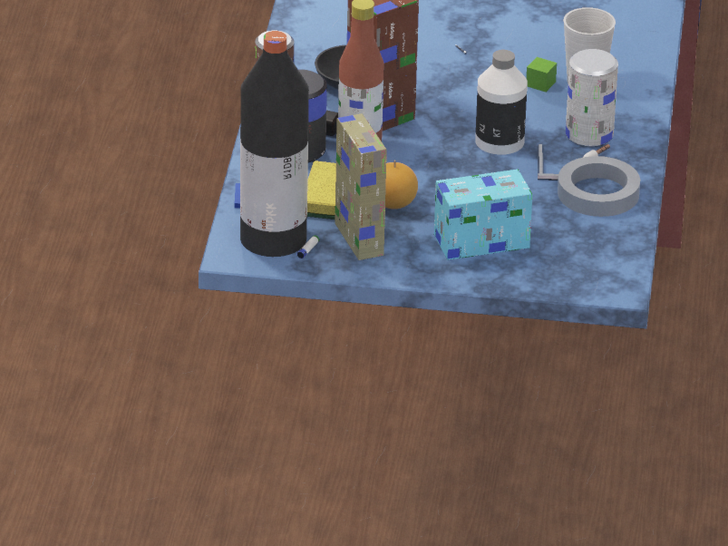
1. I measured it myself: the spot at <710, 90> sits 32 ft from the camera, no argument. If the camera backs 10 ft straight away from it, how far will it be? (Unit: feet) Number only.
42
